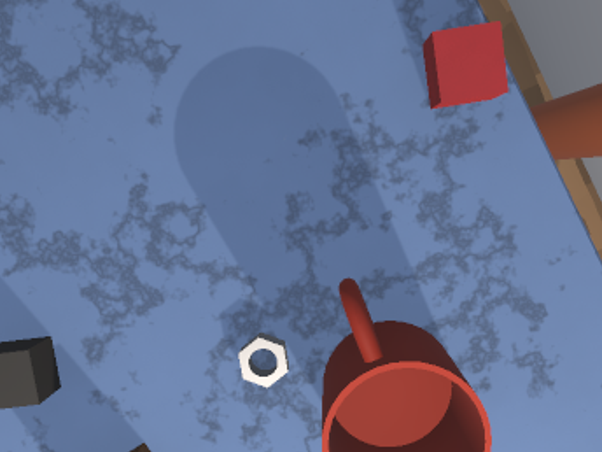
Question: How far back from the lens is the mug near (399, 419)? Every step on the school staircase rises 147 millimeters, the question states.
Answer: The depth is 381 millimeters.

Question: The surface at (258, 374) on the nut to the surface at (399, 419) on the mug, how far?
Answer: Around 88 millimeters.

